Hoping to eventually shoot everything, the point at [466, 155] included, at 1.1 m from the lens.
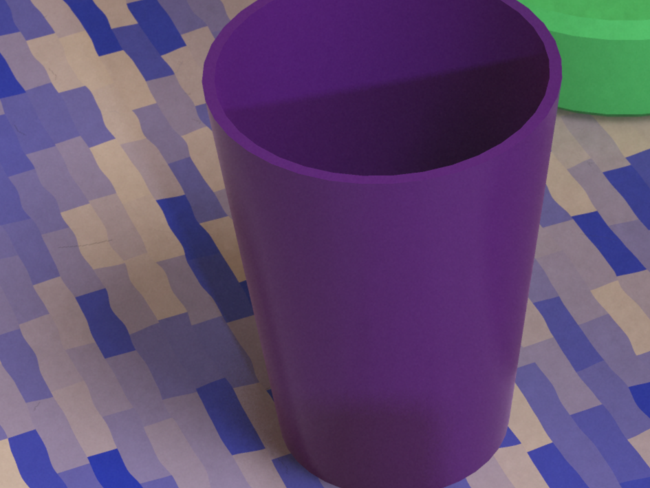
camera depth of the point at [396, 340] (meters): 0.758
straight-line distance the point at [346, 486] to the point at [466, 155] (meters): 0.091
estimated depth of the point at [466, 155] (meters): 0.804
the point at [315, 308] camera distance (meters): 0.756
